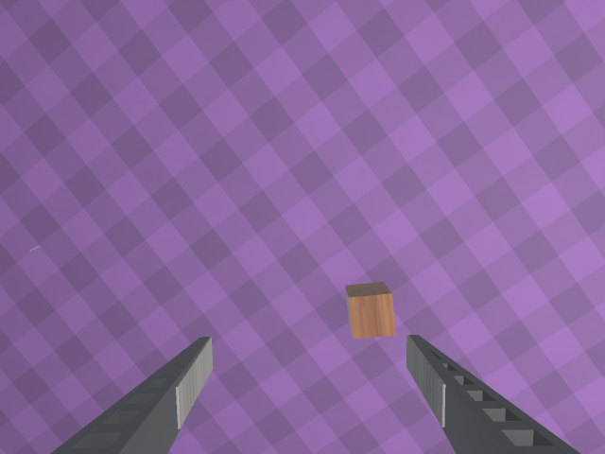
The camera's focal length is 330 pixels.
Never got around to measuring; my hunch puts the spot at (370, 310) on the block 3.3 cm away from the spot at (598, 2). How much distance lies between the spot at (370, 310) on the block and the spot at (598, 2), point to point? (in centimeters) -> 23.1 cm
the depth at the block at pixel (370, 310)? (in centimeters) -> 19.8 cm
